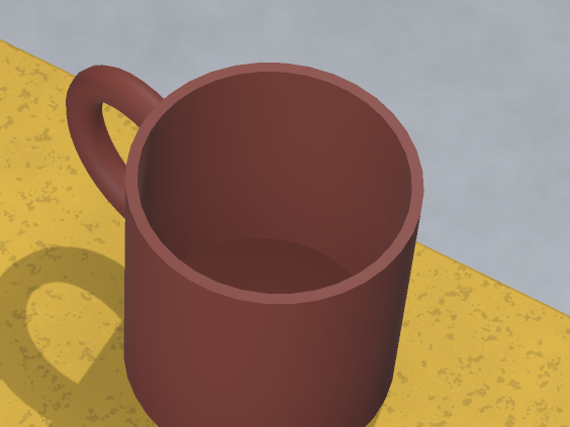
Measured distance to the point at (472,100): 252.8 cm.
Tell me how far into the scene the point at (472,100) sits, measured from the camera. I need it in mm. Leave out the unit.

2528

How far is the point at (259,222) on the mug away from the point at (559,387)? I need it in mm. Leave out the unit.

132

